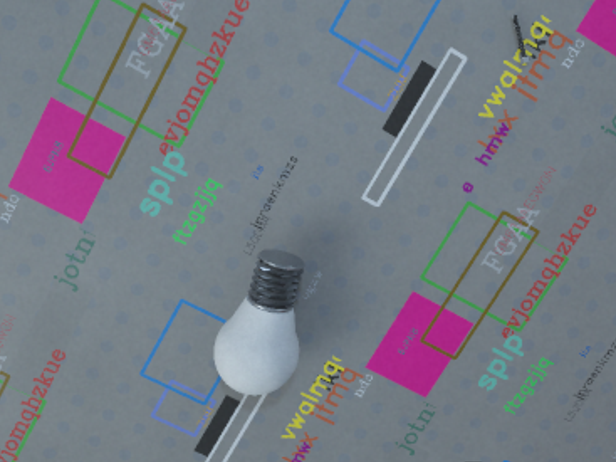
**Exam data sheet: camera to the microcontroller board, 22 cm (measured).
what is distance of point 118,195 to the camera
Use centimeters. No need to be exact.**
35 cm

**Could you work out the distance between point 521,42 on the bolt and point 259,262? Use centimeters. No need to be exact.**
18 cm

